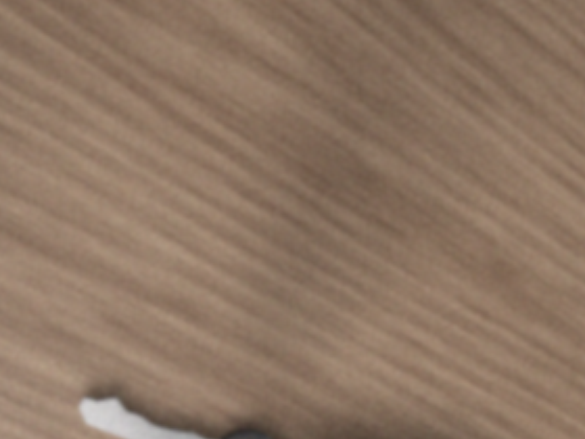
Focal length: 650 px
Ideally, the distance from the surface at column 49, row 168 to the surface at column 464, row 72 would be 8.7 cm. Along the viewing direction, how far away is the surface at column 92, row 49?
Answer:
roughly 12.5 cm
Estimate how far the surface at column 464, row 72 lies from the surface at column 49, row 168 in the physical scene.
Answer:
roughly 9 cm
